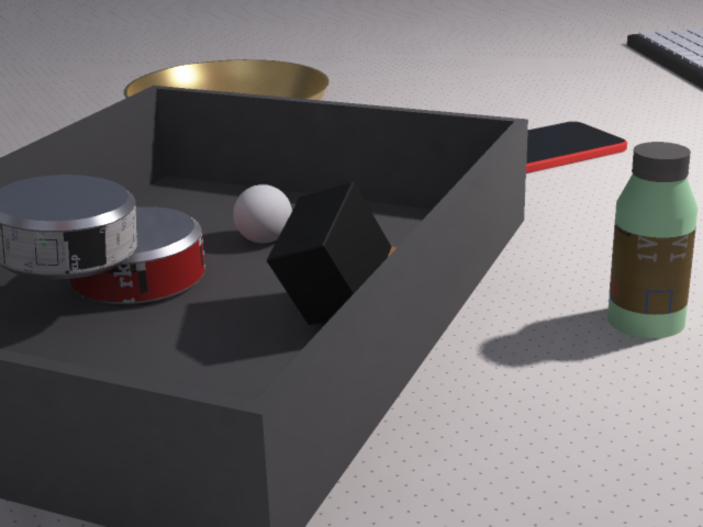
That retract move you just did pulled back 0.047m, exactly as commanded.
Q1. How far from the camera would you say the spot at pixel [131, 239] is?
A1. 0.636m from the camera.

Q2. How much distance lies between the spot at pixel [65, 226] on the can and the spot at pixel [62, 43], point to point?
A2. 0.805m or so.

